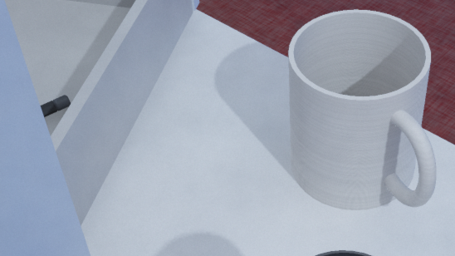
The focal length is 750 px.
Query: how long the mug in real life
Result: about 0.126 m
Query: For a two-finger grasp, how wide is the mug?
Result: about 0.08 m
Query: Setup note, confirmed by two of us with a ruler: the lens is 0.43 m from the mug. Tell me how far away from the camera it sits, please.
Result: 0.43 m
